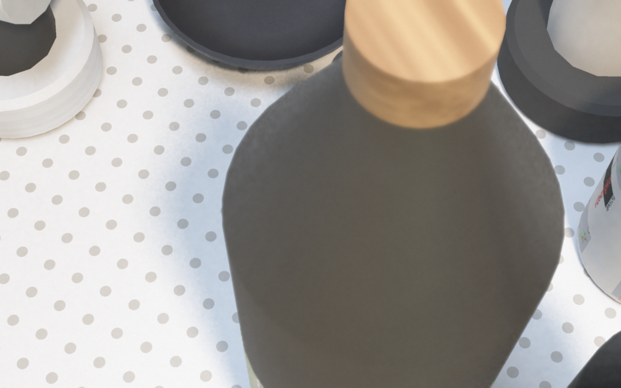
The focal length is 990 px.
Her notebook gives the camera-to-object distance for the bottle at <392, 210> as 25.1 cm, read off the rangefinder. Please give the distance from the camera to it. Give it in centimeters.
25.1 cm.
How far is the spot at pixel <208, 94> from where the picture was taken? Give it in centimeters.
Approximately 65.8 cm.
